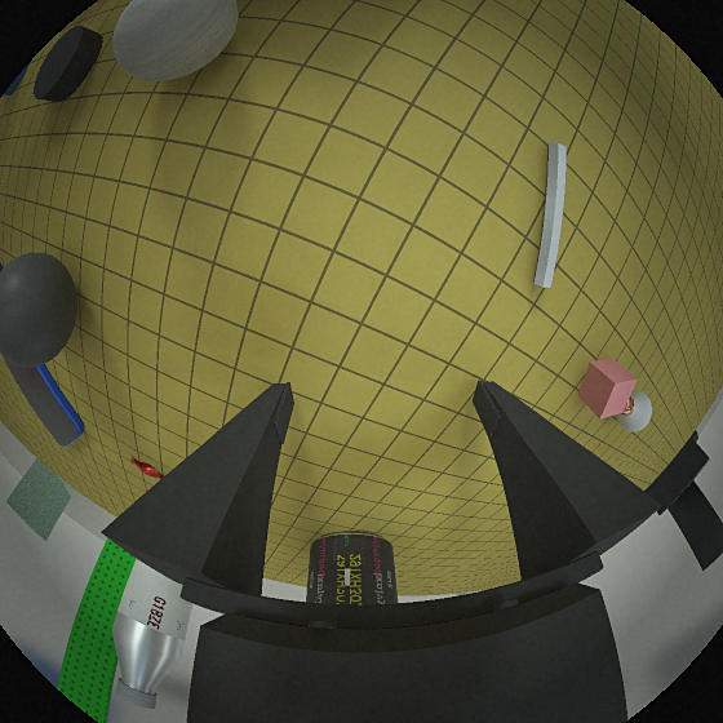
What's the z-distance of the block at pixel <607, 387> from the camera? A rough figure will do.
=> 4 inches.
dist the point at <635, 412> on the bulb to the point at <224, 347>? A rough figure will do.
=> 9 inches.
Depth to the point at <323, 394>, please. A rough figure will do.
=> 5 inches.
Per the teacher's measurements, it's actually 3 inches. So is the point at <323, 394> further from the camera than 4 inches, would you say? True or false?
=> False.
